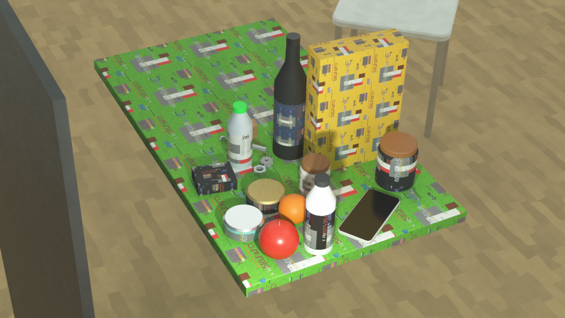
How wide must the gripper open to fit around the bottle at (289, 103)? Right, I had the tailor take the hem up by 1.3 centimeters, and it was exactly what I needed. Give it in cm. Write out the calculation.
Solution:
Distance from the camera ≈ 211.7 cm
Edge pixels: (273, 95), (305, 96)
Size in pixels = √((305 − 273)² + (96 − 95)²) = 32 px
Focal length ≈ 980 px
Real size = distance from the camera × size in pixels / focal length = 211.7 × 32 / 980 = 6.9 cm
